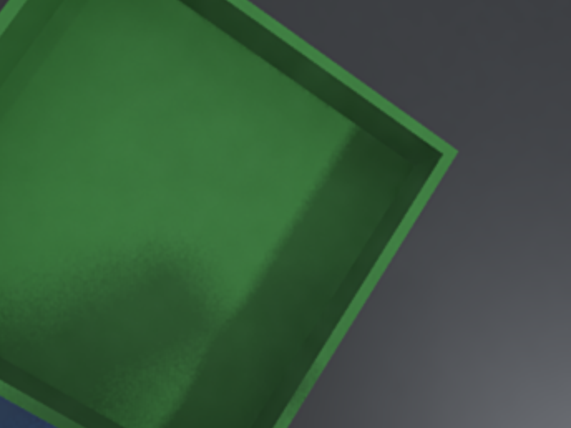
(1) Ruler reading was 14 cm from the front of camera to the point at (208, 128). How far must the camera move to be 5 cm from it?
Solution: It works out to 9 cm.
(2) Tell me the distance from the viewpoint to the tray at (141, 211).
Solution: 13.8 cm.
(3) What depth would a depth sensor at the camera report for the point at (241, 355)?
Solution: That's 13.8 cm.
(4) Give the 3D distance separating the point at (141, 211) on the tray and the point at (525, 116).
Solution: Straight line: 7.1 cm.
